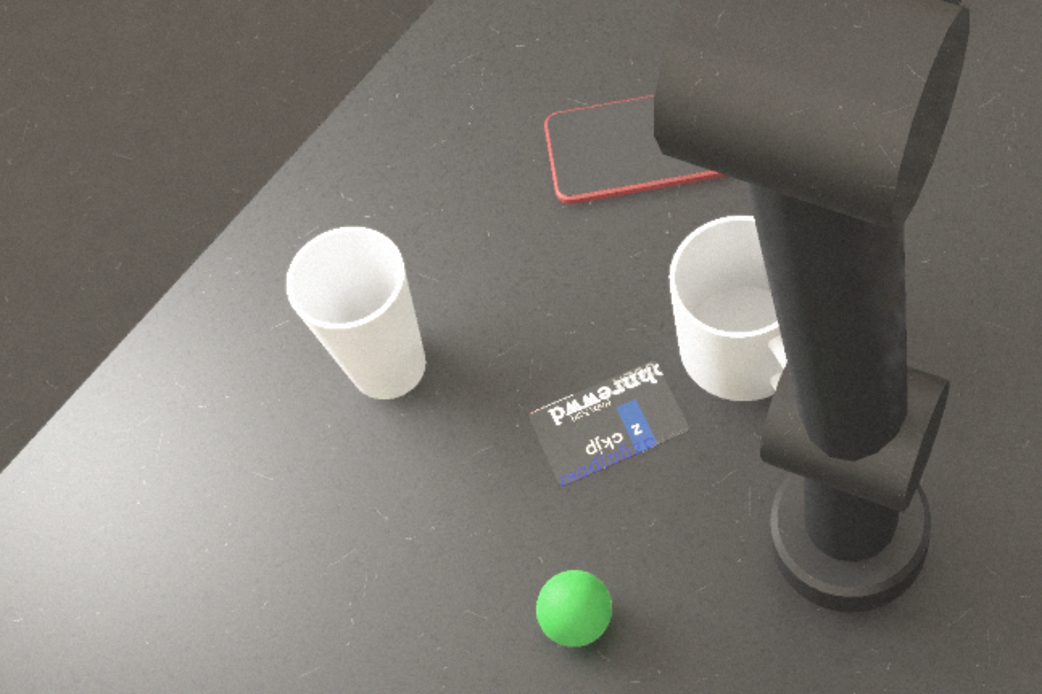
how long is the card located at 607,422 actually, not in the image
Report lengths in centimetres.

8.4 centimetres

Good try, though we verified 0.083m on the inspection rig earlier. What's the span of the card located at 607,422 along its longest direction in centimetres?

8.3 centimetres

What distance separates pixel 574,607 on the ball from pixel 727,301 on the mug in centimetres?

22.7 centimetres

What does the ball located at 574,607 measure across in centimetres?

4 centimetres

